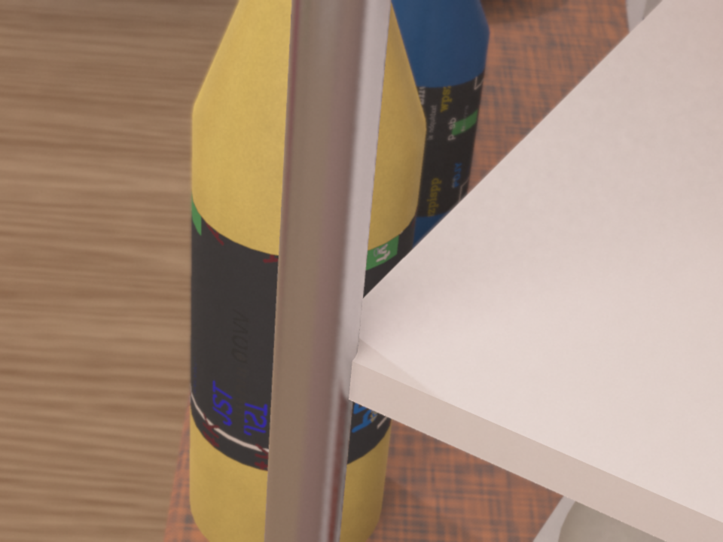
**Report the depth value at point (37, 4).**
about 214.6 centimeters

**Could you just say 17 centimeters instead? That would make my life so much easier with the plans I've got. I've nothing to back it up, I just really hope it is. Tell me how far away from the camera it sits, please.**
about 214.6 centimeters

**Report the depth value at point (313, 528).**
about 24.8 centimeters

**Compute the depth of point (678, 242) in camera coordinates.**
about 26.3 centimeters

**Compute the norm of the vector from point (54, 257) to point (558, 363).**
about 147.2 centimeters

